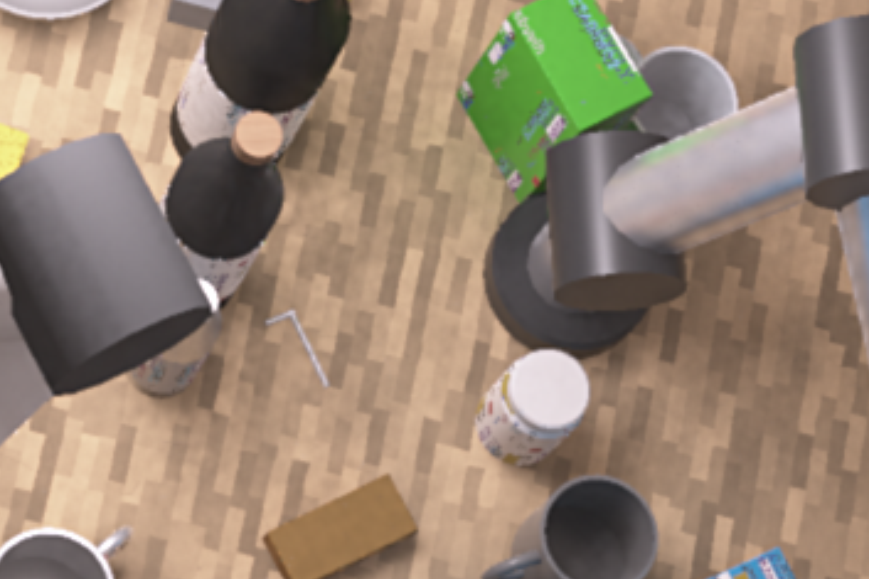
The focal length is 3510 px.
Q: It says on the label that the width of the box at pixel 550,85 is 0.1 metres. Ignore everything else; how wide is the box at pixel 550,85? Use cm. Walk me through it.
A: True size = 10.0 cm (given)
No estimate is needed, so the answer is 10.0 cm.
